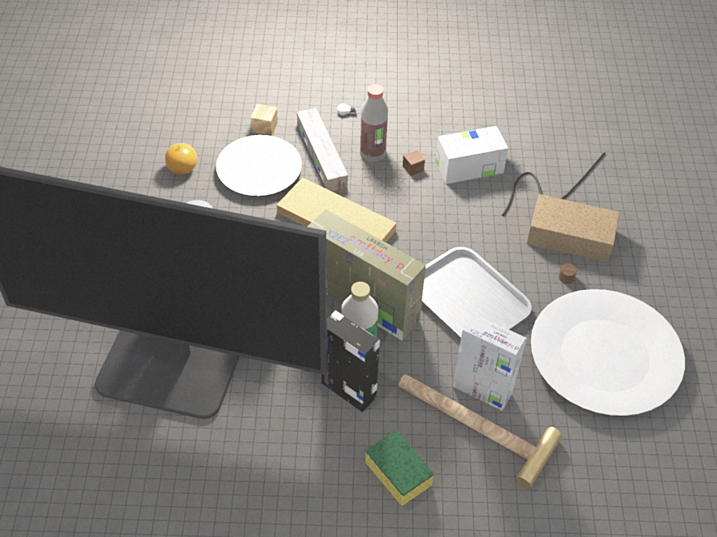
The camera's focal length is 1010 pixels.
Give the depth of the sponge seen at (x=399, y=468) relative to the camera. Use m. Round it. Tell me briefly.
About 1.6 metres.
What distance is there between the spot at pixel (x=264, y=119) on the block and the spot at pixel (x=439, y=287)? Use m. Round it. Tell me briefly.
About 0.5 metres apart.
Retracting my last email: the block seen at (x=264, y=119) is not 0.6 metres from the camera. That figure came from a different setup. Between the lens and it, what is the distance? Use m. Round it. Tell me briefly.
Estimated at 2.1 metres.
